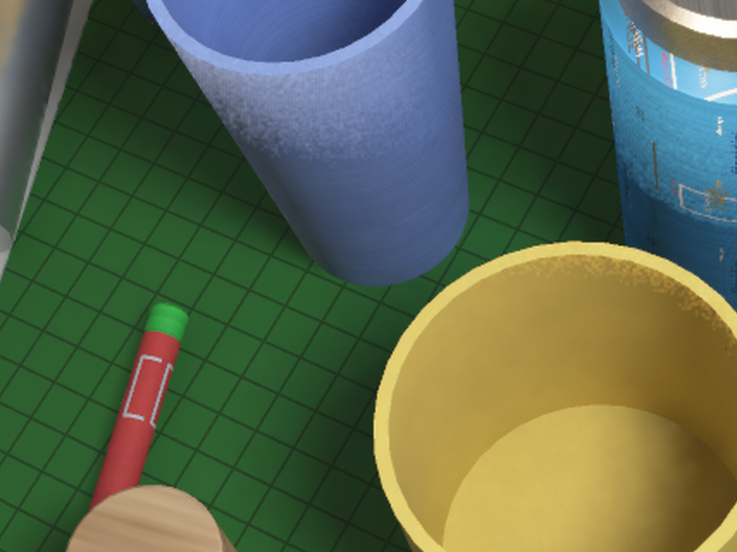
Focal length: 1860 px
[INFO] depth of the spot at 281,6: 45 cm
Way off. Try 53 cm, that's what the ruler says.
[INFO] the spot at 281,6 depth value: 53 cm
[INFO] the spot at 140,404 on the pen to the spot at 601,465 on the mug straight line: 14 cm
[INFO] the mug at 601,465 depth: 52 cm
